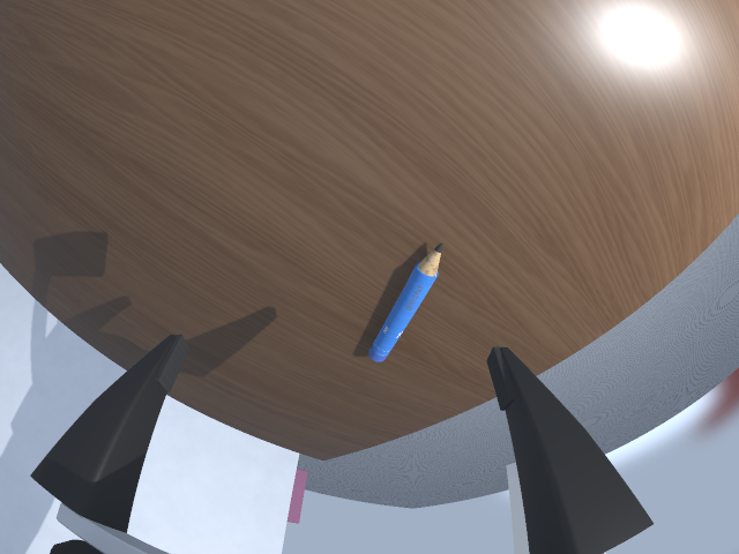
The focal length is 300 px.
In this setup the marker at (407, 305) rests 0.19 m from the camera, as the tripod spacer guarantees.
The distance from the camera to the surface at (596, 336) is 0.22 m.
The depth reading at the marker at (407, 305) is 0.19 m.
